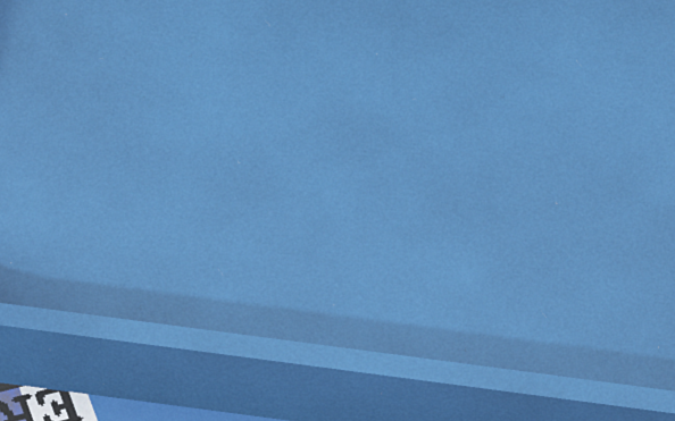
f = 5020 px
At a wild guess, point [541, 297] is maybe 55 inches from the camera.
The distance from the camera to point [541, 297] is 40 inches.
